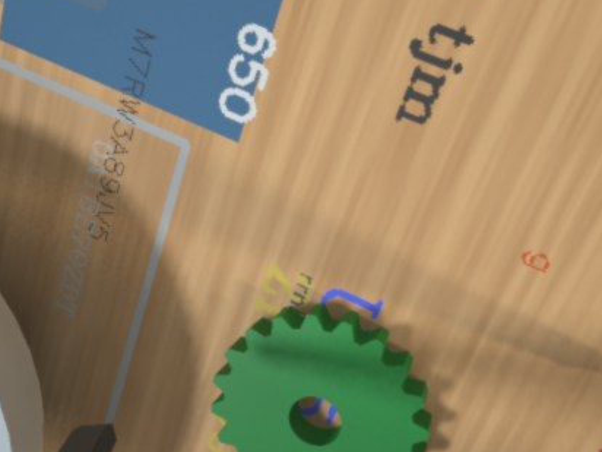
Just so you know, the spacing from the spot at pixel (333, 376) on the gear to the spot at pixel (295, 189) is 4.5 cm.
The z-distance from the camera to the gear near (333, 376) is 13.9 cm.
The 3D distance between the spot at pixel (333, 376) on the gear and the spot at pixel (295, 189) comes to 4.5 cm.
